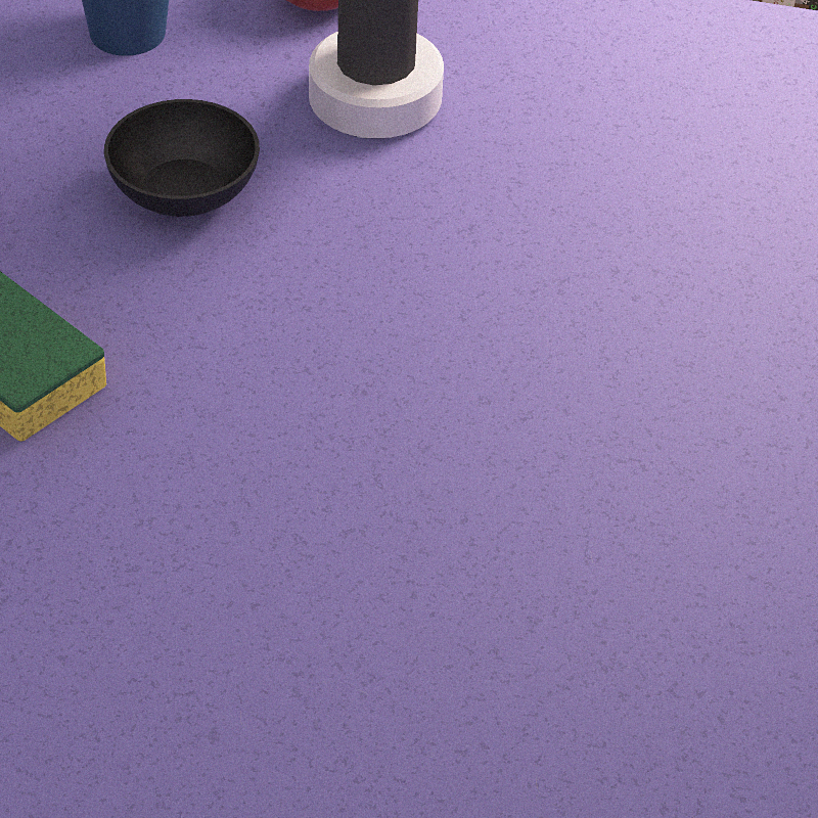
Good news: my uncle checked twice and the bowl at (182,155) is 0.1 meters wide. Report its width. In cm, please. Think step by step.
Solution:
Physical span = 10.0 cm (from the question)
So the width is 10.0 cm.
